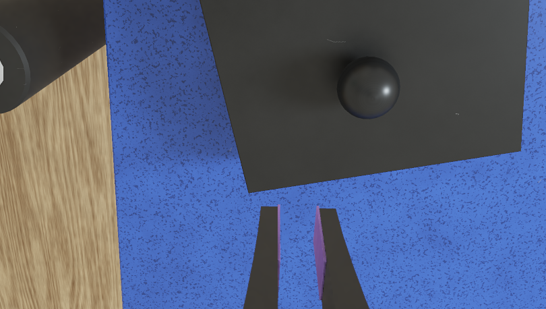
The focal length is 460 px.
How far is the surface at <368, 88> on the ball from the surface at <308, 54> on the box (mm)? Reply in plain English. From the surface at <368, 88> on the ball to the surface at <308, 54> on the box it is 57 mm.
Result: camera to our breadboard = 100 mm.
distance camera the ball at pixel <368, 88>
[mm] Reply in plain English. The distance from the camera to the ball at pixel <368, 88> is 302 mm.
